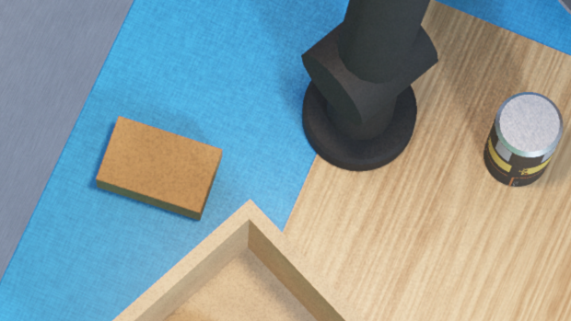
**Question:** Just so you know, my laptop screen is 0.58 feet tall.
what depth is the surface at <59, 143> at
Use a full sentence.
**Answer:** The z-distance from the camera to the surface at <59, 143> is 11.5 feet.

